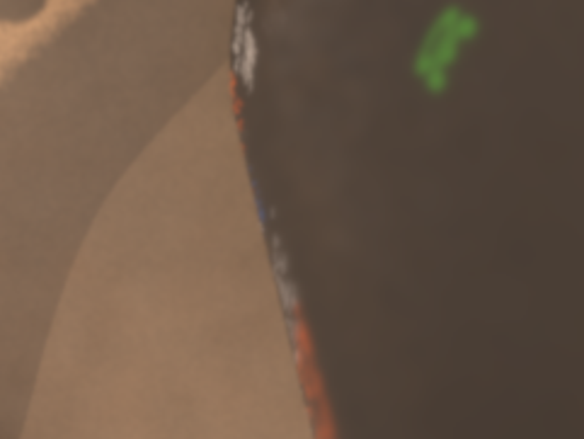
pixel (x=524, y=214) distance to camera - 3.4 centimeters.
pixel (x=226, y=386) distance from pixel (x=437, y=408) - 10.2 centimeters.
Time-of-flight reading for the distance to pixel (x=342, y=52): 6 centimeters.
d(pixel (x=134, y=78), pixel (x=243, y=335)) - 3.2 centimeters.
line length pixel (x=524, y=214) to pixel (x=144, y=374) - 10.3 centimeters.
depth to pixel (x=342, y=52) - 6 centimeters.
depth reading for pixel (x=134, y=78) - 12 centimeters.
